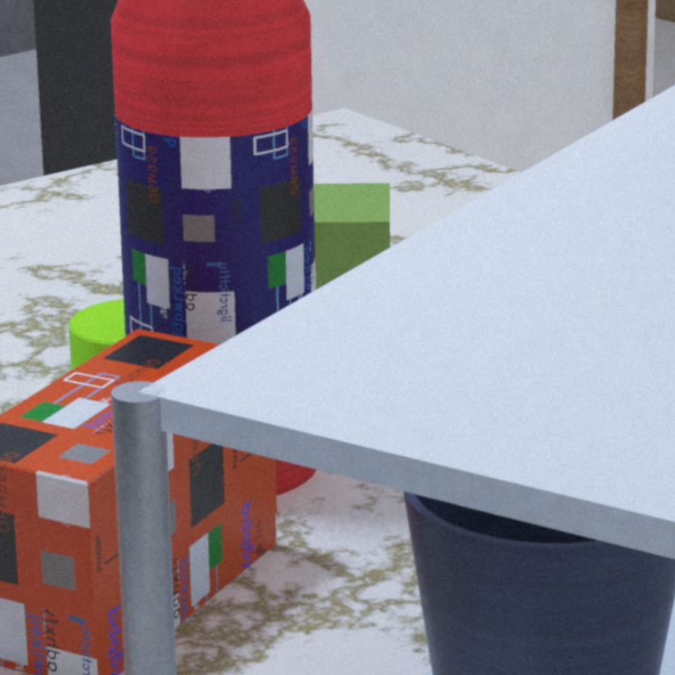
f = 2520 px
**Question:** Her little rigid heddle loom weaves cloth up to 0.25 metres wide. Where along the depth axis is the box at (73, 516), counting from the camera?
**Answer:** about 0.83 metres

